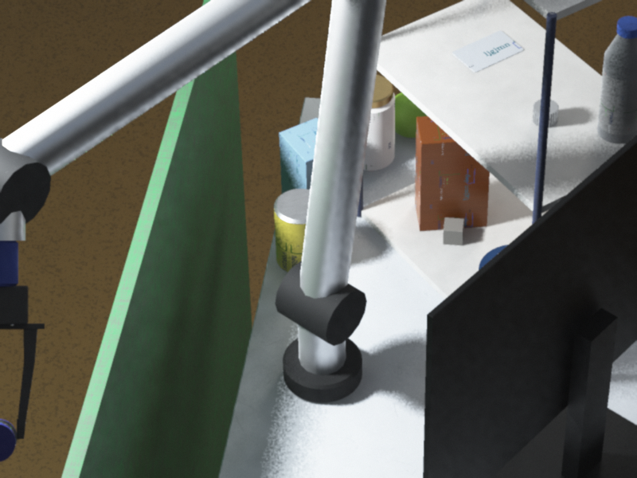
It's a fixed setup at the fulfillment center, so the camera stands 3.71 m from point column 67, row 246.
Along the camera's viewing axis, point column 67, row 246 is 3.71 m out.
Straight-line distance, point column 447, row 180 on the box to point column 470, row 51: 0.19 m.
